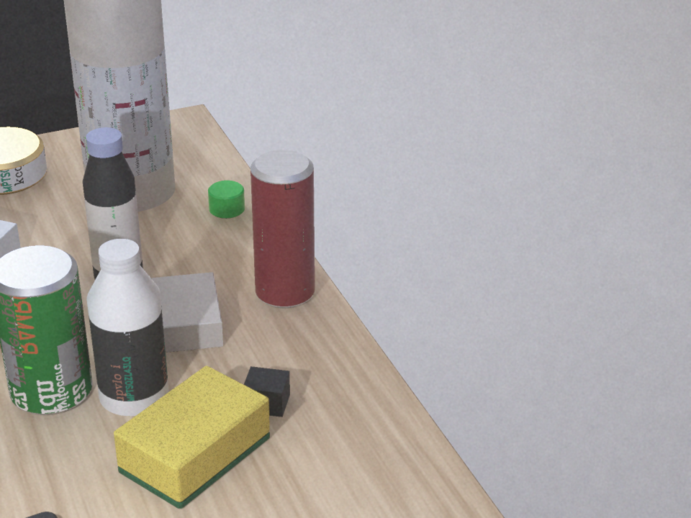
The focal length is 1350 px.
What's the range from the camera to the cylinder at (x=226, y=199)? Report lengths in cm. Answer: ~129.1 cm.
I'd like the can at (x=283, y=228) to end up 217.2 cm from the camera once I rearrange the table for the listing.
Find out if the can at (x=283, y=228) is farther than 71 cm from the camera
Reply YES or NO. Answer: YES.
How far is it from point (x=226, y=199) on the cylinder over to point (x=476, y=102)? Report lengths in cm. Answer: ~167.5 cm.
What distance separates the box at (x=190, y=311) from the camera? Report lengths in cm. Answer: ~113.3 cm.
